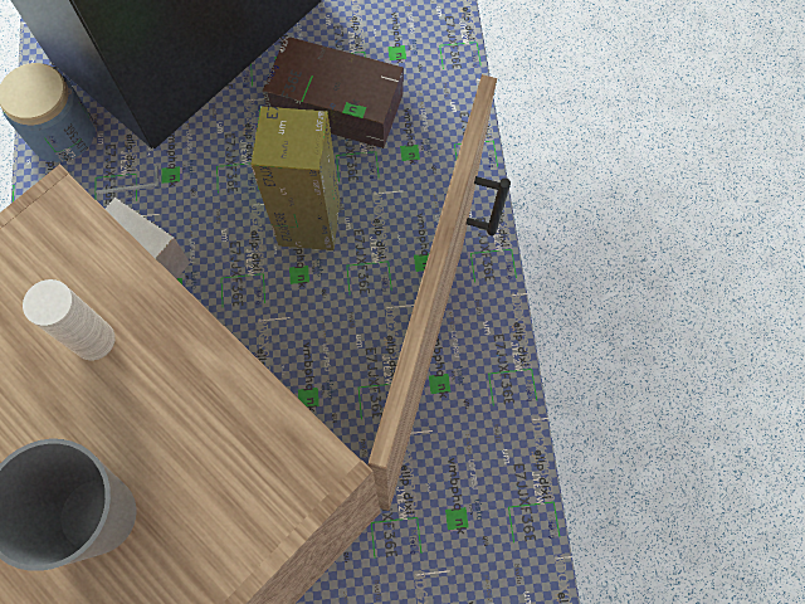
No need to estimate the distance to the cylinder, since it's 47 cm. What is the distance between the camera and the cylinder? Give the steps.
Distance ≈ 47.0 cm (as stated)
No estimate is needed, so the answer is 47.0 cm.
